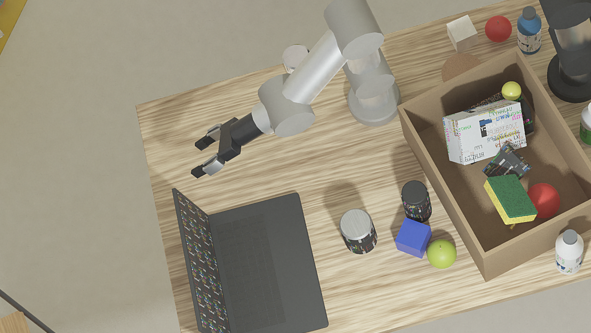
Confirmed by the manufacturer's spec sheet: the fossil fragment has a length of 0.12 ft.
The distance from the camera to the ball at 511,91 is 9.7 ft.
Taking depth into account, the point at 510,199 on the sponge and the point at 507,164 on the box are 0.3 ft apart.
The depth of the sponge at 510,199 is 9.4 ft.
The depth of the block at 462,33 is 10.3 ft.
